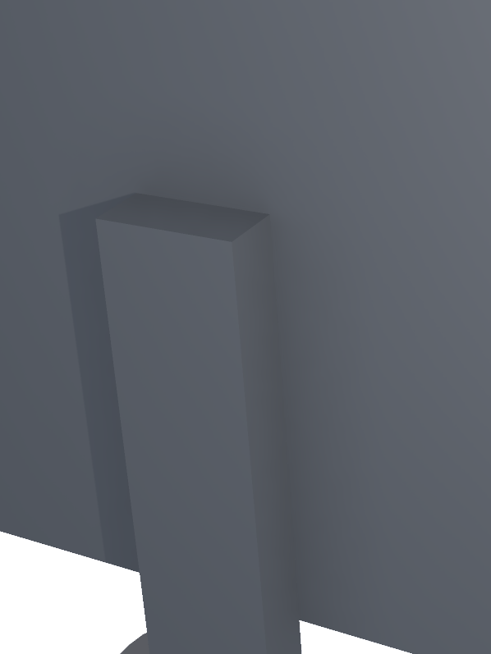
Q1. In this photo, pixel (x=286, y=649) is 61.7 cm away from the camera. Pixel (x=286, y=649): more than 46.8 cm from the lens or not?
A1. yep

